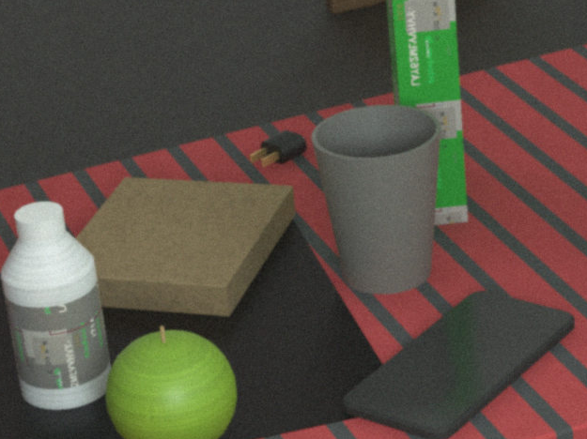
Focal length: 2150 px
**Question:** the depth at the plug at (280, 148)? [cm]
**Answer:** 163

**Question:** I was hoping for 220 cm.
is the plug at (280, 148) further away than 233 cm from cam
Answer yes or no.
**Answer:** No

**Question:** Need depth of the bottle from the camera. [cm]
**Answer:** 133

